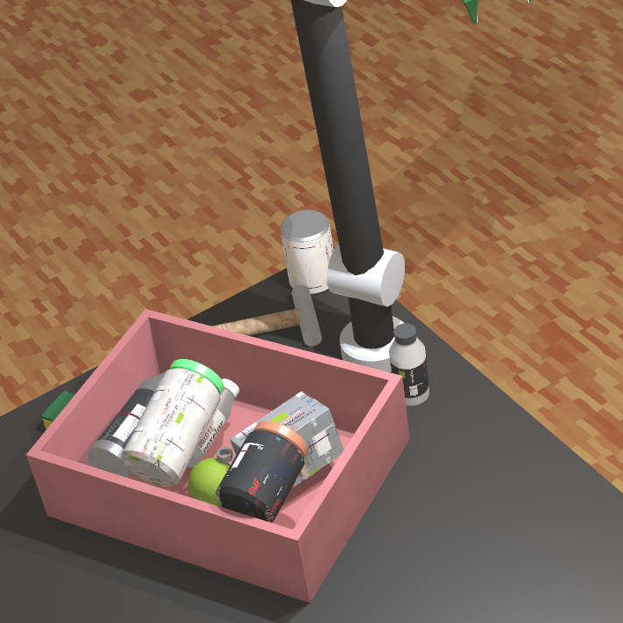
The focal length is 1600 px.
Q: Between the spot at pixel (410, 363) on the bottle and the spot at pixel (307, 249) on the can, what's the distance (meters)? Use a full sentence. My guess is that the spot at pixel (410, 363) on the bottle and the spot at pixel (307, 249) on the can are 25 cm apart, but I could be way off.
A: The distance from the spot at pixel (410, 363) on the bottle to the spot at pixel (307, 249) on the can is 0.29 meters.
